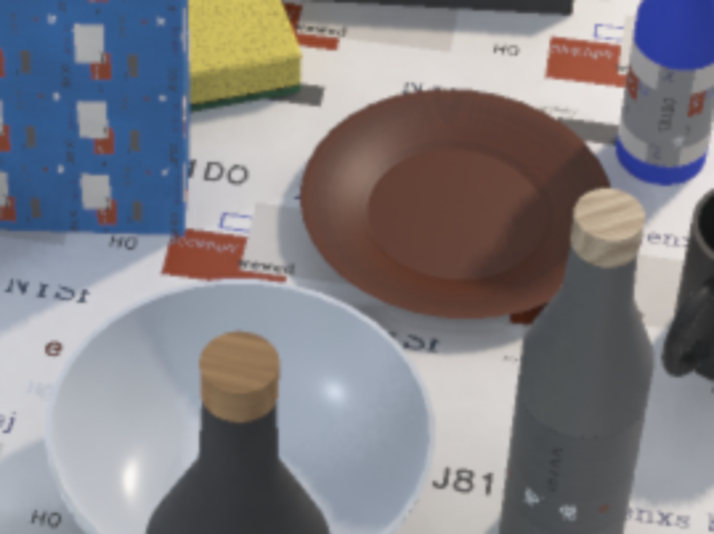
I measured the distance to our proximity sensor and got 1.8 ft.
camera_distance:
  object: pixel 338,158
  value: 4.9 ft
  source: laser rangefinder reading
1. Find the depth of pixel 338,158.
4.9 ft
